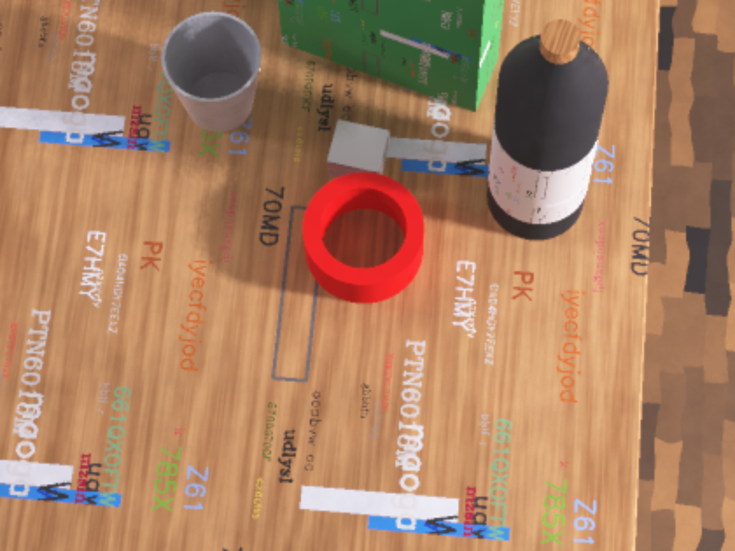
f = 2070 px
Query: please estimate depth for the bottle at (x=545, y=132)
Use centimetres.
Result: Around 164 cm.
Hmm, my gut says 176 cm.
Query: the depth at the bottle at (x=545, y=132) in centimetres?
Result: Around 164 cm.
